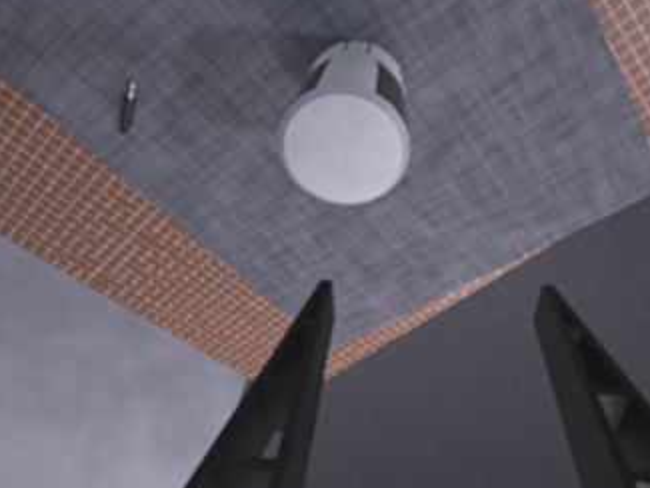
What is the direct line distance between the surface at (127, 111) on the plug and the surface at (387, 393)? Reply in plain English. A string stretched from the surface at (127, 111) on the plug to the surface at (387, 393) would measure 1812 millimeters.
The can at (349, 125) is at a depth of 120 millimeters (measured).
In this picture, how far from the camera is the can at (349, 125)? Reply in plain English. Measured from the camera, the can at (349, 125) is 120 millimeters away.
